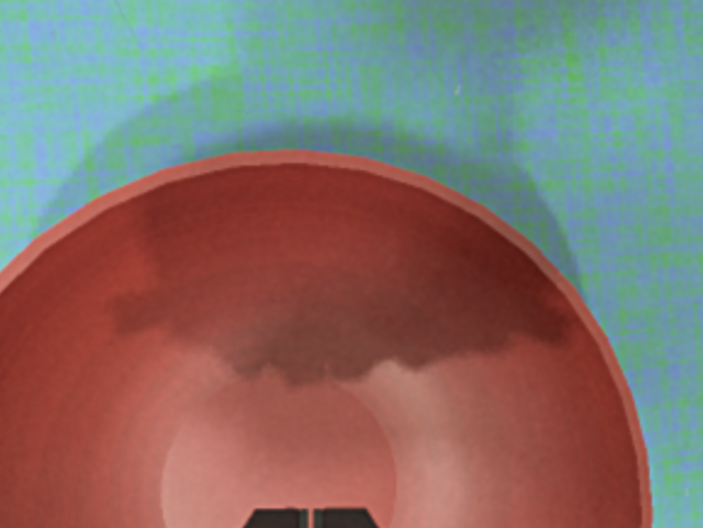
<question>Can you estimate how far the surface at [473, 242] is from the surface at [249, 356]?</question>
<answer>Around 71 mm</answer>
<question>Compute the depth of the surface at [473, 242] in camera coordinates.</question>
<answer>Around 157 mm</answer>
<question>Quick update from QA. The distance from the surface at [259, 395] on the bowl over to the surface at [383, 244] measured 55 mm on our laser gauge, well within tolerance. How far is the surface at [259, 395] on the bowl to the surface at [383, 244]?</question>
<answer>55 mm</answer>
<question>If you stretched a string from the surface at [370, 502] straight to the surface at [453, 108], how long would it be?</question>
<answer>Around 122 mm</answer>
